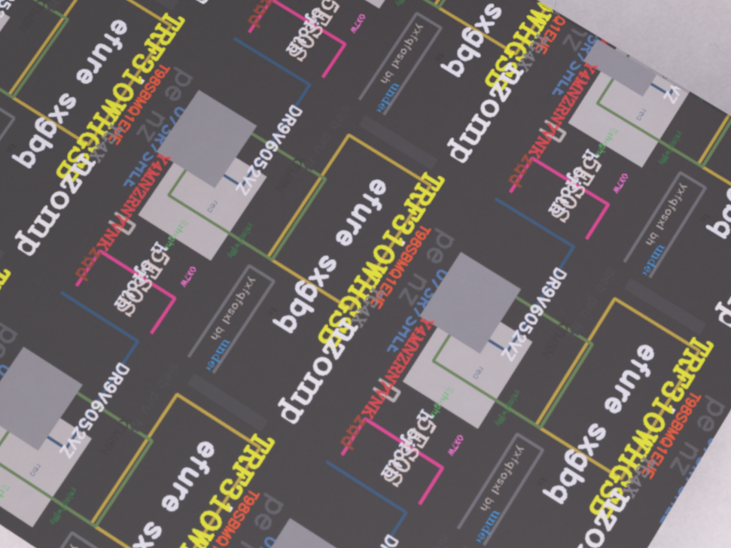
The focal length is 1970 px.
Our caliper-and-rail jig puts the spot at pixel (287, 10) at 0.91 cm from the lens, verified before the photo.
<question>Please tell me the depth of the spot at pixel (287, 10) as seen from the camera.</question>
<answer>I think there's been a mix-up: it looks like 42.6 cm, not 0.91 cm.</answer>
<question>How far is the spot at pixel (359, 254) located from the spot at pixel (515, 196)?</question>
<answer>around 3.5 cm</answer>
